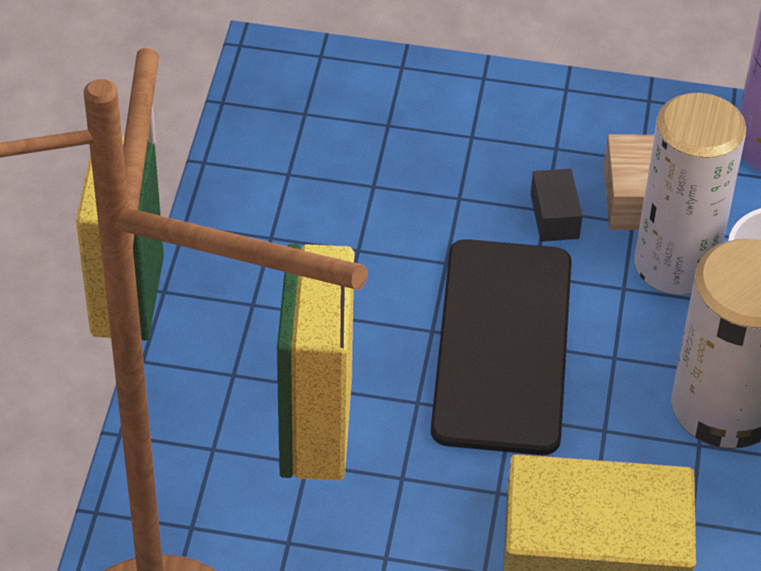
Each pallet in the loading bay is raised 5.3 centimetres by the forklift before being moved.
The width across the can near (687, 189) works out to 5.2 centimetres.
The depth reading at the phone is 138.1 centimetres.
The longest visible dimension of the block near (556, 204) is 4.8 centimetres.
